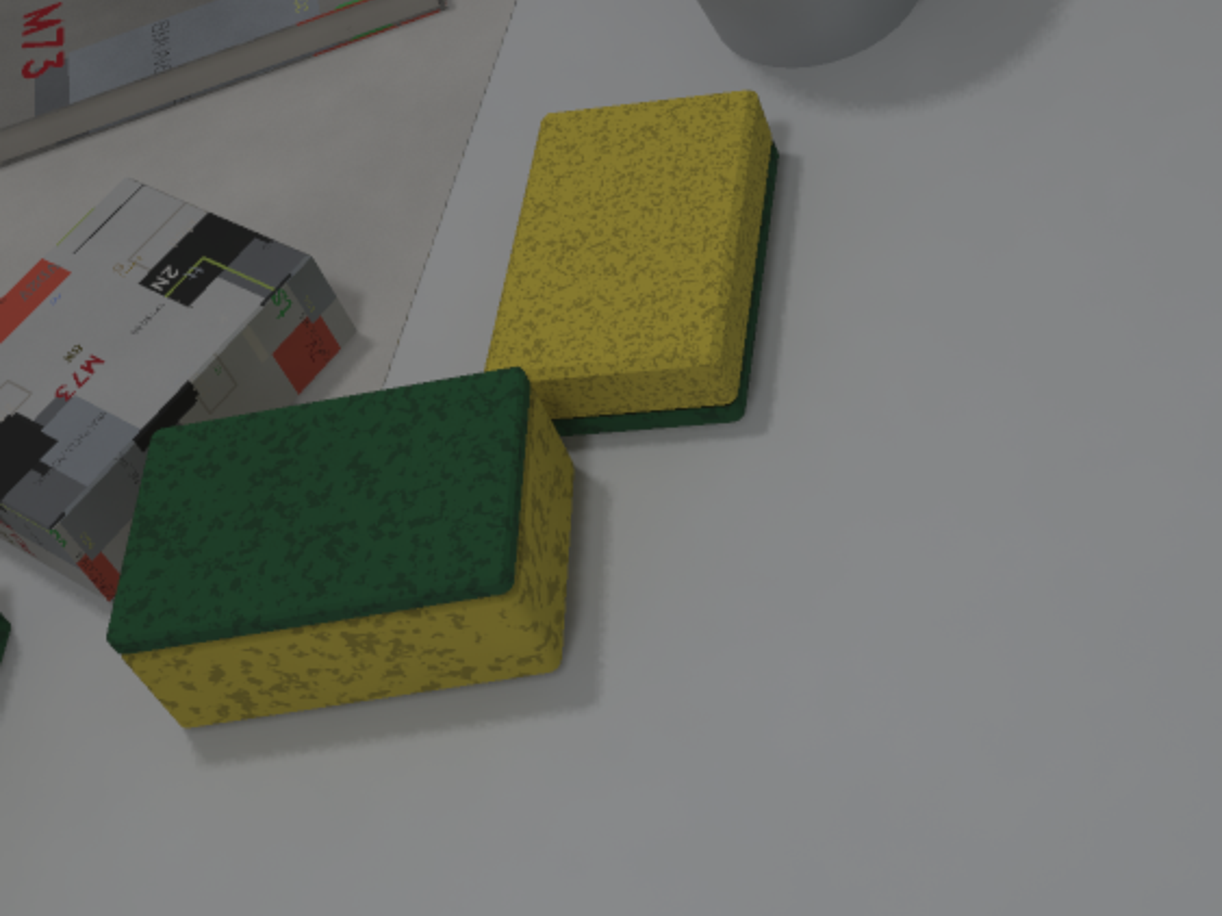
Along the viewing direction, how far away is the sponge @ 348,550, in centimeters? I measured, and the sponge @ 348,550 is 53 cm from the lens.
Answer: The depth of the sponge @ 348,550 is 53 cm.
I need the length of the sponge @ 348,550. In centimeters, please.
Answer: The longest visible dimension of the sponge @ 348,550 is 11 cm.
